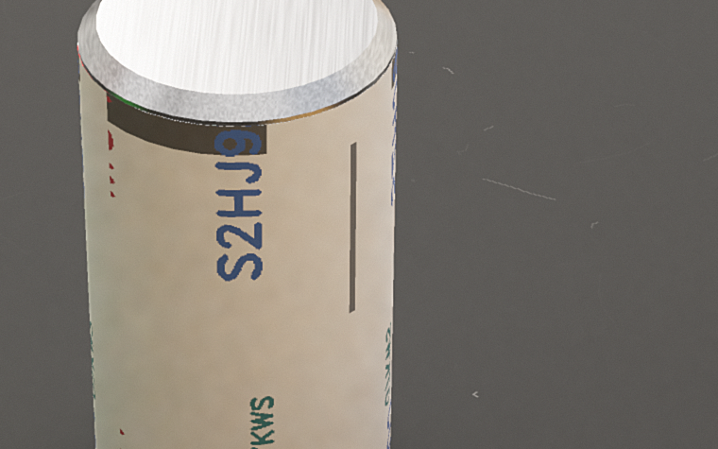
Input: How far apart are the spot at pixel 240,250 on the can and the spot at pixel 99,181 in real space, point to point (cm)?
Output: As the crow flies, the spot at pixel 240,250 on the can to the spot at pixel 99,181 is 3.4 centimeters.
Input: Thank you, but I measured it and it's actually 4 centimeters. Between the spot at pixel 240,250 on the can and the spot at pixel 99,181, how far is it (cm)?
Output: The vector from the spot at pixel 240,250 on the can to the spot at pixel 99,181 has a length of 4 centimeters.
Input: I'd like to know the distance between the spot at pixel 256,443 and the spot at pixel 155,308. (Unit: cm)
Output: Between the spot at pixel 256,443 and the spot at pixel 155,308, the distance is 4.5 centimeters.
